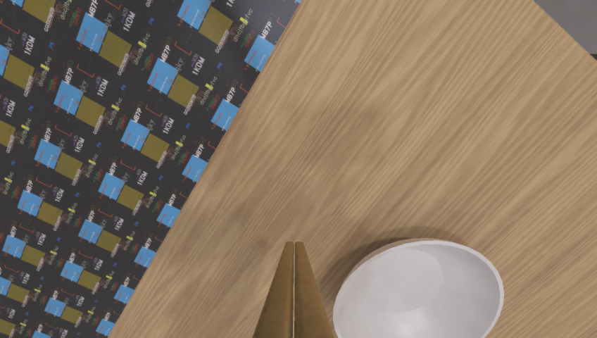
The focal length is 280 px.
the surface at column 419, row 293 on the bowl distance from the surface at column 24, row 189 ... 1.381m
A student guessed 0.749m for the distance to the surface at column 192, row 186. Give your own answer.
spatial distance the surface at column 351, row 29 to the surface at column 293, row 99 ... 0.059m
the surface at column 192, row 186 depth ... 1.052m
